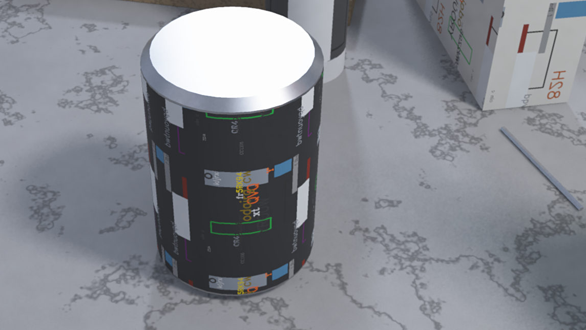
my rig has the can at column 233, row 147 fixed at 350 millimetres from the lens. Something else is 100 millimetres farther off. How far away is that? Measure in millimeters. 450 millimetres
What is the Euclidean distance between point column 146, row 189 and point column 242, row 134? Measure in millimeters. 133 millimetres
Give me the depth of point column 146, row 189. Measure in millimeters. 464 millimetres
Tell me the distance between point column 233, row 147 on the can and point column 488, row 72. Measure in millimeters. 212 millimetres
